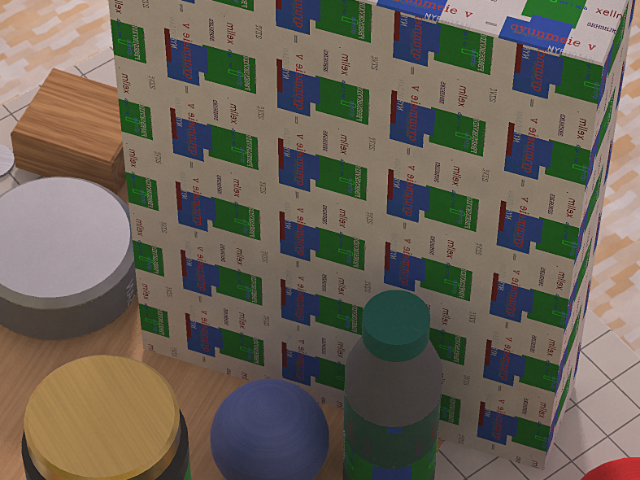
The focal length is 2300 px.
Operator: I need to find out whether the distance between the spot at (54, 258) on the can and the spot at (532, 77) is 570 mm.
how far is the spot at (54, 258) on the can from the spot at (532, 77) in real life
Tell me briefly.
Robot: Just about 336 mm.
